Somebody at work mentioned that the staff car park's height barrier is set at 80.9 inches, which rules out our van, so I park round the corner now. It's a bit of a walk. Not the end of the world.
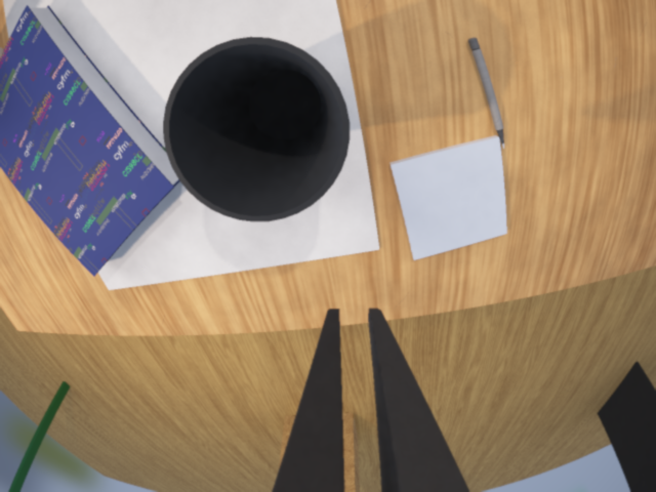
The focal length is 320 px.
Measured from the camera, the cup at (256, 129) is 8.3 inches away.
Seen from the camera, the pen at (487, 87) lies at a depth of 7.6 inches.
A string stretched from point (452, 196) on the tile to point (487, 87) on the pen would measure 3.5 inches.
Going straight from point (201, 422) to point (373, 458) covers 50.5 inches.
